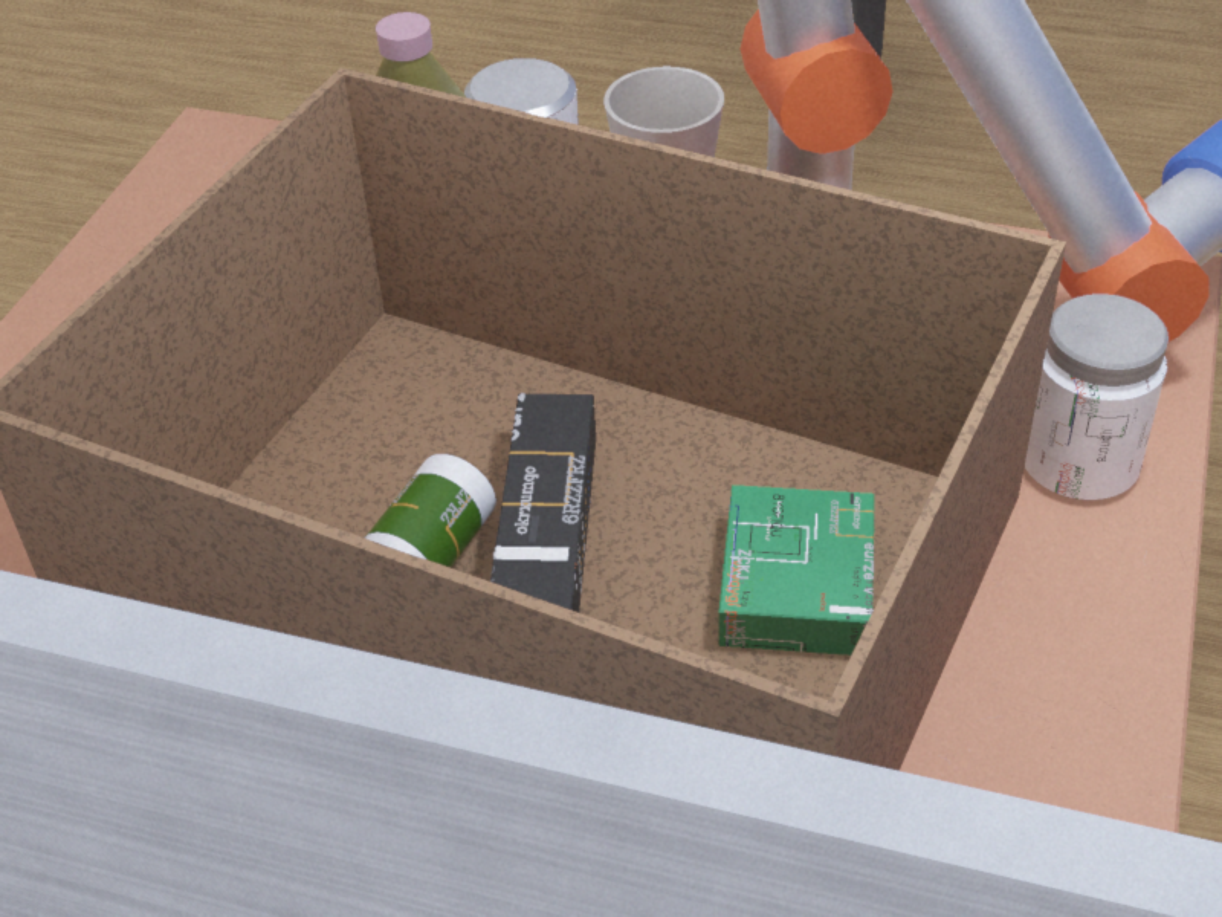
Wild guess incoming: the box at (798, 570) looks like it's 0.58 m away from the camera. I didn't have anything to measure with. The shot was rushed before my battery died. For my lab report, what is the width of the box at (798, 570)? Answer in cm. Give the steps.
Distance from the camera ≈ 83.2 cm
Endpoints: (725, 564), (873, 575)
Apparent span = sqrt((873 - 725)^2 + (575 - 564)^2) = 148 px
Focal length ≈ 1690 px
Real span = distance from the camera * apparent span / focal length = 83.2 * 148 / 1690 = 7.3 cm
